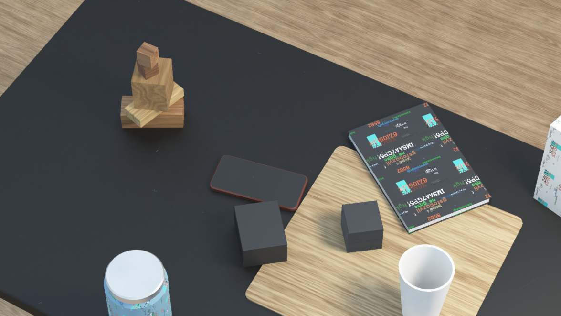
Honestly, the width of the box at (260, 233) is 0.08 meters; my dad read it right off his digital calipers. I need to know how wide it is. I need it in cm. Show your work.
Physical size ≈ 8.0 cm, as given
No estimate is needed, so the answer is 8.0 cm.
